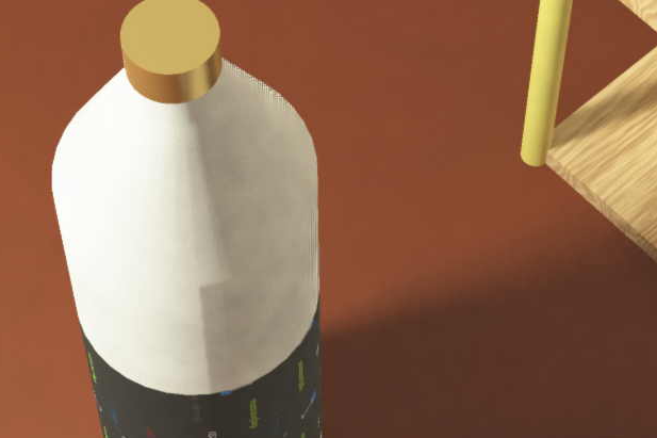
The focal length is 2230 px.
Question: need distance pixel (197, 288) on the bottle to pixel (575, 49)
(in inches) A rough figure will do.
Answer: 15

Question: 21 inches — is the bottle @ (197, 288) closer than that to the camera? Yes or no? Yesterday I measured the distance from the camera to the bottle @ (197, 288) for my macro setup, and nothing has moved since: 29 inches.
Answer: No.

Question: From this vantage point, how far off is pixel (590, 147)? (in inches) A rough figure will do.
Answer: 41

